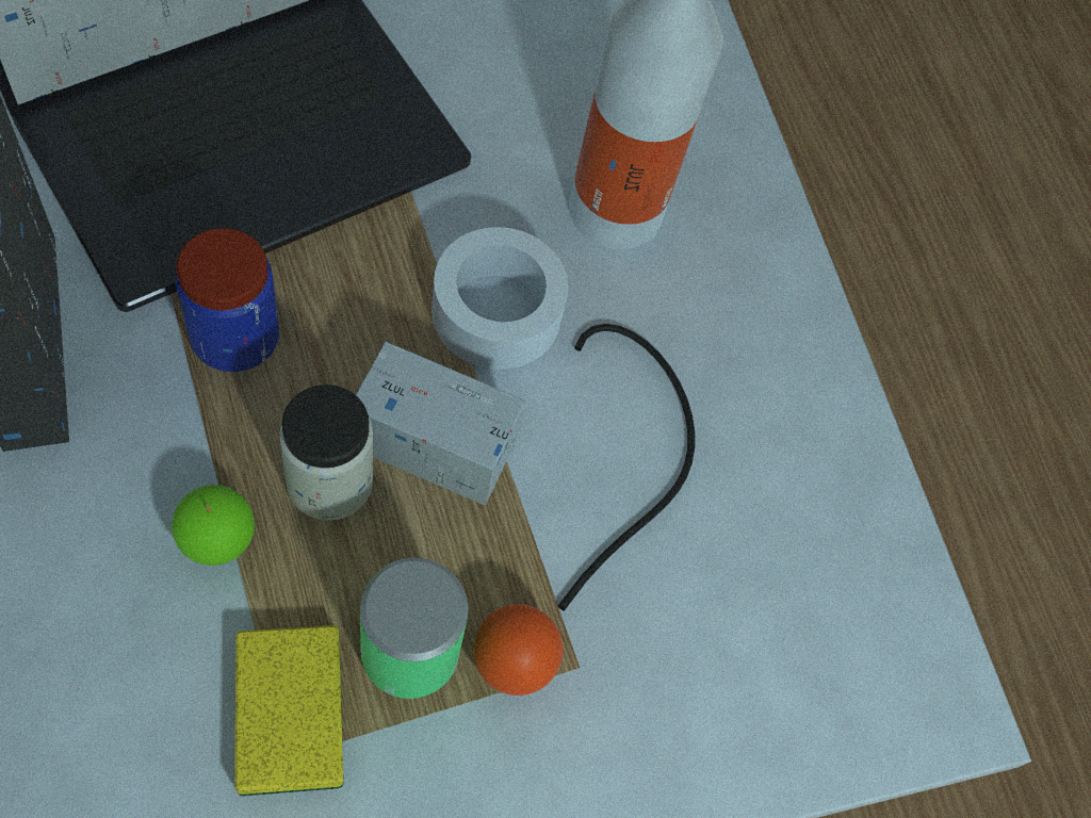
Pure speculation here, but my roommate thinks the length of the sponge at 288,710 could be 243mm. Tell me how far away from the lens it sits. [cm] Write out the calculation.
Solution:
True size ≈ 11.6 cm
Endpoints: (284, 629), (289, 792)
Size in pixels = √((289 − 284)² + (792 − 629)²) = 163 px
Focal length ≈ 1280 px
Depth = focal length × true size ÷ size in pixels = 1280 × 11.6 ÷ 163 = 91.1 cm
